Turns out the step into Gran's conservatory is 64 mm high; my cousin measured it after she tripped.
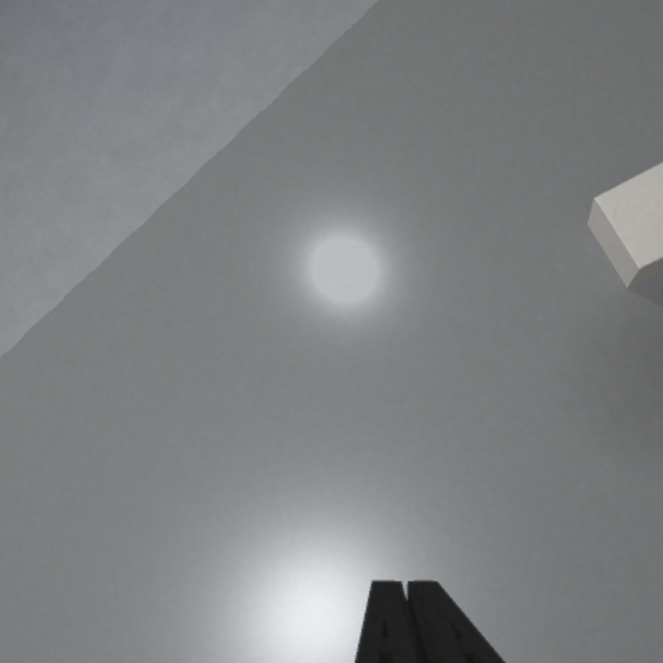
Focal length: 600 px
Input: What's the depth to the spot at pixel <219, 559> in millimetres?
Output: around 252 mm
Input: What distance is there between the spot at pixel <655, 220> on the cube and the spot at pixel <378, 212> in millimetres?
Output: around 104 mm
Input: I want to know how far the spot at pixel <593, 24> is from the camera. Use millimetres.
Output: around 239 mm
